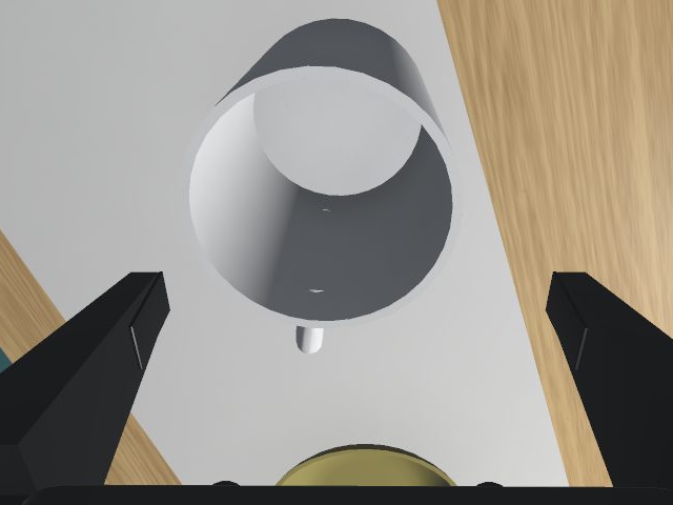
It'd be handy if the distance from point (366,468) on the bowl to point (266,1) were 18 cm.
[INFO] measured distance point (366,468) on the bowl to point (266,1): 27.4 cm
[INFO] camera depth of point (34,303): 32 cm
